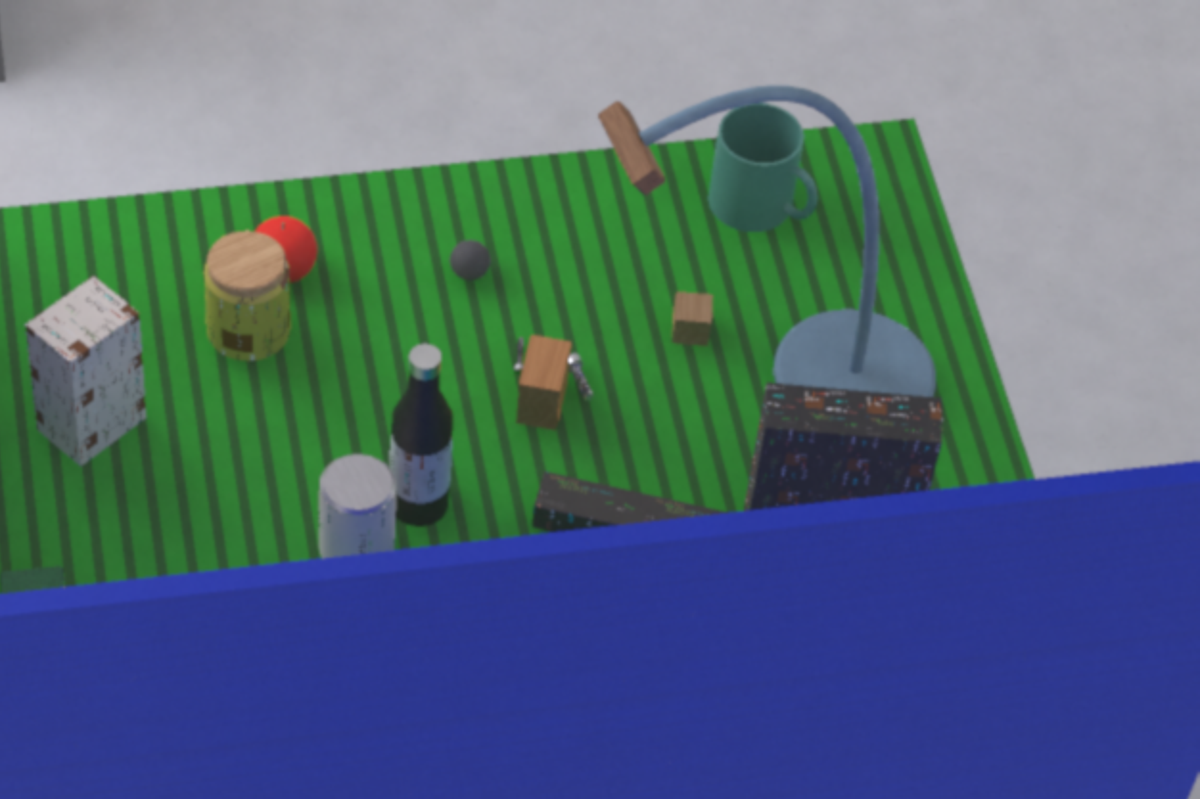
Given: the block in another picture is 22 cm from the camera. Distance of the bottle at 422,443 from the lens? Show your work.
Actual size ≈ 5.8 cm
Edge pixels: (391, 434), (450, 436)
Size in pixels = √((450 − 391)² + (436 − 434)²) = 59 px
Focal length ≈ 3240 px
Depth = focal length × actual size / size in pixels = 3240 × 5.8 / 59 = 318.5 cm
